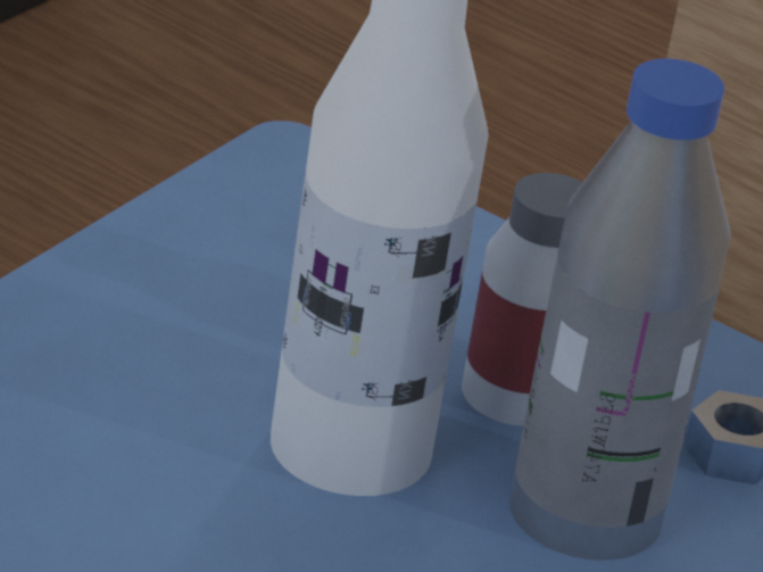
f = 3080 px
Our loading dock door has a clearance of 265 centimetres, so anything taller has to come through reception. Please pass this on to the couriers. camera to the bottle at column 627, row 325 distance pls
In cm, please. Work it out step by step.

Actual size ≈ 5.5 cm
Opposite edges: (550, 292), (710, 325)
Apparent size = √((710 − 550)² + (325 − 292)²) = 163 px
Distance = focal length × actual size ÷ apparent size = 3080 × 5.5 ÷ 163 = 103.9 cm
